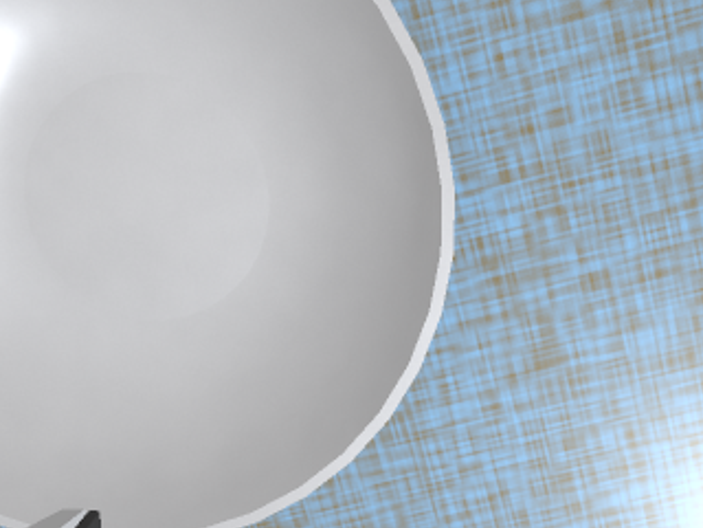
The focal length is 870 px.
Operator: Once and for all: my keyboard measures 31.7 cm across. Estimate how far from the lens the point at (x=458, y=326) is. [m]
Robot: 0.255
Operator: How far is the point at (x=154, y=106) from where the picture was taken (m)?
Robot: 0.246
